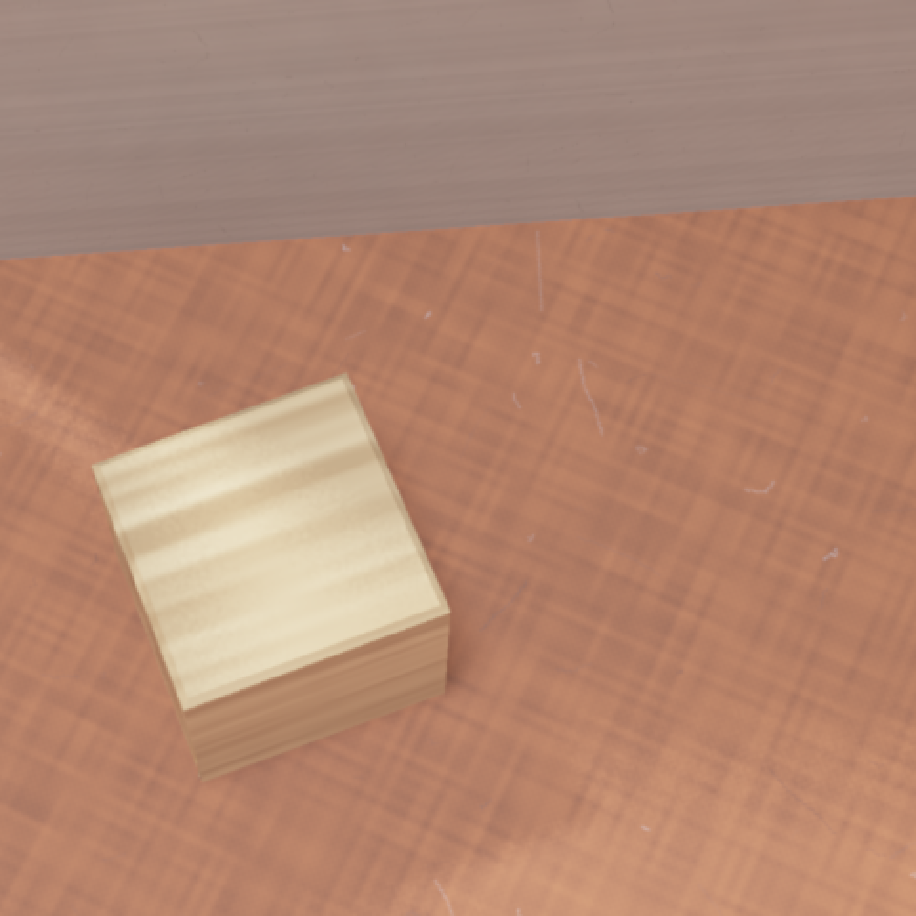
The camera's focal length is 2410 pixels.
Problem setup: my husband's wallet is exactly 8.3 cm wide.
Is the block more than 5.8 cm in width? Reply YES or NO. NO
